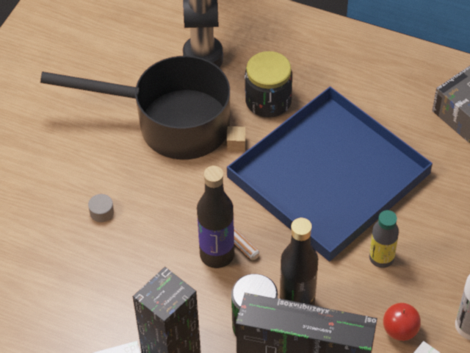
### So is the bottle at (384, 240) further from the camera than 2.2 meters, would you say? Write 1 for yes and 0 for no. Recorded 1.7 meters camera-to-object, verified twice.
0

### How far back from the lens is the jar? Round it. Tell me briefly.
Depth: 1.8 meters.

